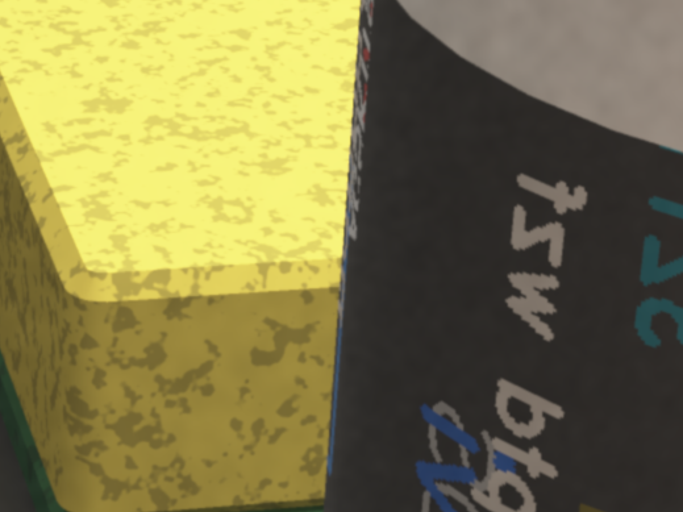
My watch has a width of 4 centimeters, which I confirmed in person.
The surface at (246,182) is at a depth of 35 centimeters.
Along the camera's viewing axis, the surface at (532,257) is 18 centimeters out.
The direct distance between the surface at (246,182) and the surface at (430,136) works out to 17 centimeters.
